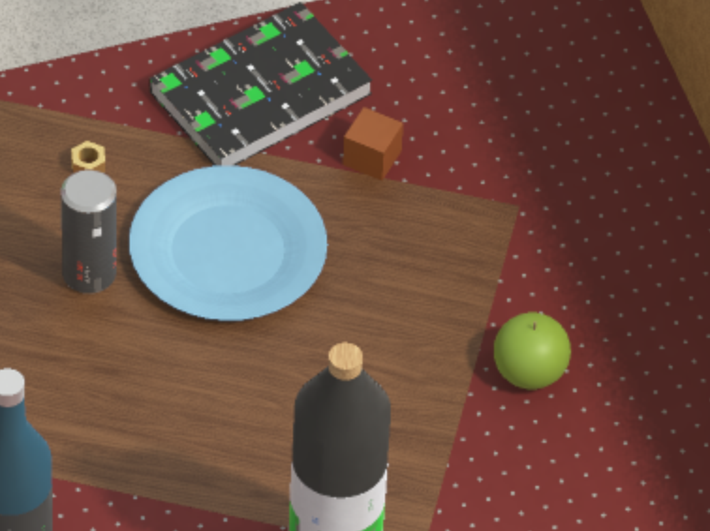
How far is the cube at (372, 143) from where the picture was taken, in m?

5.12

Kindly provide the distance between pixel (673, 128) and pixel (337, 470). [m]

0.7

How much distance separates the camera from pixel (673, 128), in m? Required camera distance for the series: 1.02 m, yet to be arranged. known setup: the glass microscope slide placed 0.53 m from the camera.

5.2

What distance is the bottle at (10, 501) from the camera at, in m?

4.67

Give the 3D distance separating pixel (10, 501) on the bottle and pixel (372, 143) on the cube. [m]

0.65

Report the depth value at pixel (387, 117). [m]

5.14

